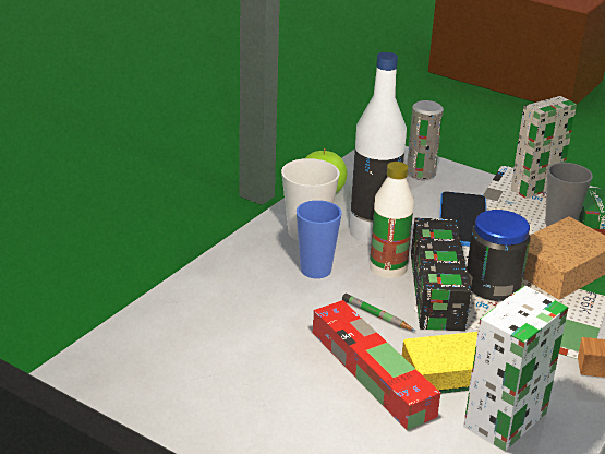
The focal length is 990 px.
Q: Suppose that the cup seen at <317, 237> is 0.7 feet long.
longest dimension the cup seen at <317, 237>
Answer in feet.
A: It's 0.7 feet long.
